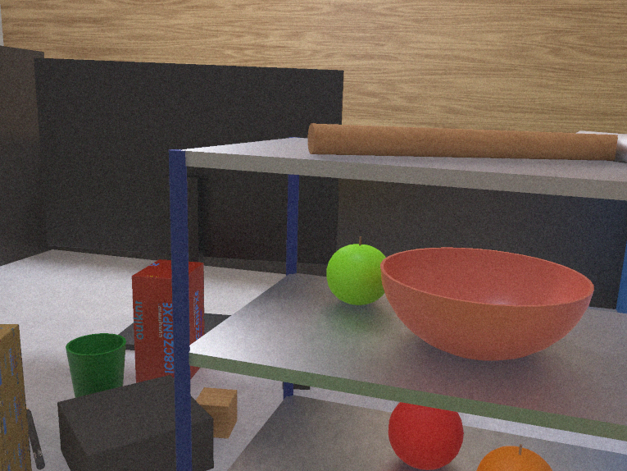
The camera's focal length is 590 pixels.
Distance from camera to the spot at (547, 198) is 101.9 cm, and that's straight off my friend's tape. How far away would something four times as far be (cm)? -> It works out to 407.6 cm.
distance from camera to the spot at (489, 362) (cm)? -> The depth is 42.3 cm.
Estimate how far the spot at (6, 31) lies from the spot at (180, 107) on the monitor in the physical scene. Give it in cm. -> It comes to 254.9 cm.
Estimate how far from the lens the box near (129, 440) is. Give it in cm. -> It's 49.9 cm away.
